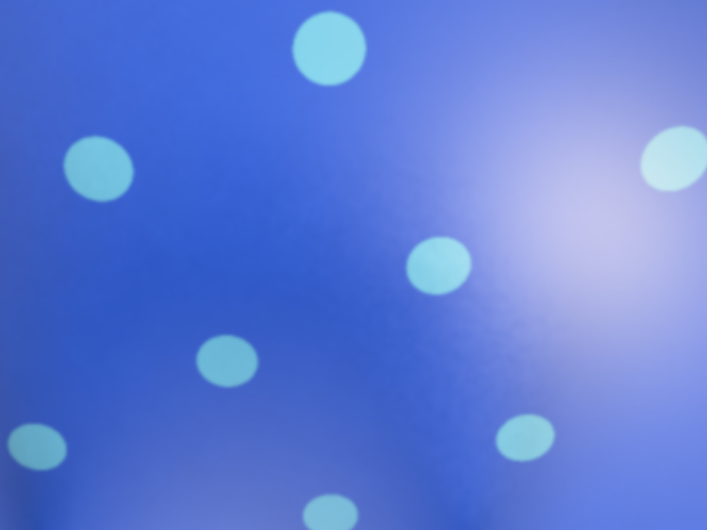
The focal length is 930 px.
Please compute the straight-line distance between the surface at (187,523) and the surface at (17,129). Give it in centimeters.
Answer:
That's roughly 4cm.
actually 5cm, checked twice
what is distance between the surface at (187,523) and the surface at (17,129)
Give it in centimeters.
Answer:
I get 5cm.
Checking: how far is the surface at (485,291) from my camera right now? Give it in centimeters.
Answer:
The camera is 10cm from the surface at (485,291).
